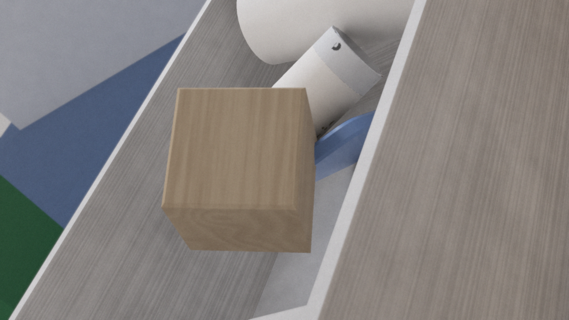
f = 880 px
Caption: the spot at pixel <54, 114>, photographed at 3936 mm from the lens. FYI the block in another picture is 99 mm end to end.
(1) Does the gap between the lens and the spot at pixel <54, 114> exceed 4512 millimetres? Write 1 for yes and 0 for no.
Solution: 0
